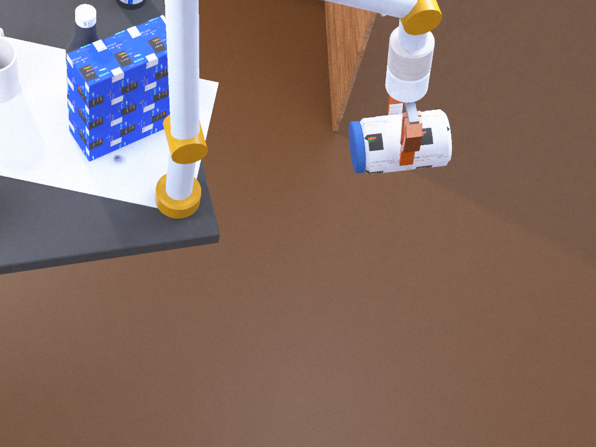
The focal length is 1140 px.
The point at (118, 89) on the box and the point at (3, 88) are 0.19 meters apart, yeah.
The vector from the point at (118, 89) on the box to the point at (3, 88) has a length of 0.19 meters.
